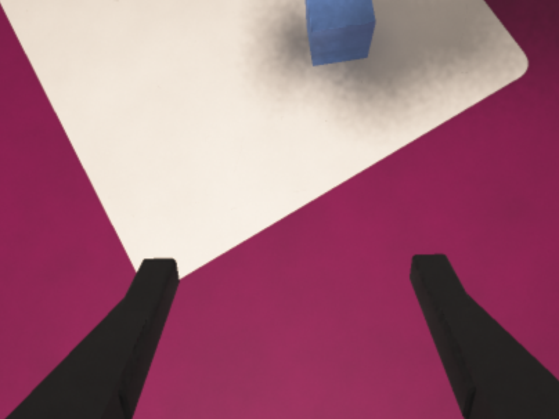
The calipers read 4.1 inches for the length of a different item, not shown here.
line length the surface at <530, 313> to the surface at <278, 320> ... 6 inches.
